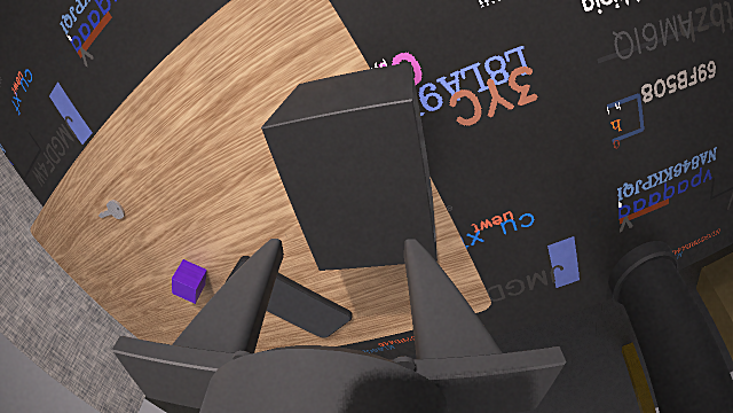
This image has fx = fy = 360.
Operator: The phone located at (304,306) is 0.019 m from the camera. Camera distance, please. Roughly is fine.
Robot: It looks closer to 0.4 m, so I'd double-check that 0.019 m.
